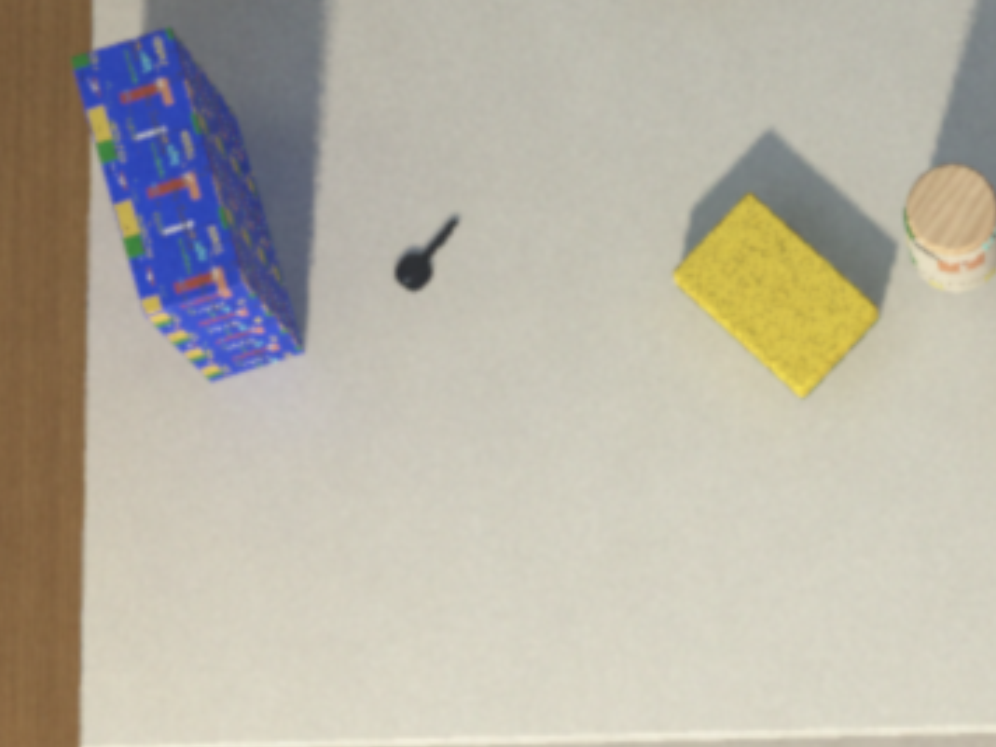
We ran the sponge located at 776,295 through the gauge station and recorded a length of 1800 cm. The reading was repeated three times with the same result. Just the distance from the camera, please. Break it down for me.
1800 cm can't be right, so I'll go by the picture.
Physical span ≈ 11.5 cm
Edge pixels: (707, 233), (844, 357)
Apparent span = √((844 - 707)² + (357 - 233)²) = 185 px
Focal length ≈ 5060 px
Depth = focal length · physical span / apparent span = 5060 · 11.5 / 185 = 314.5 cm
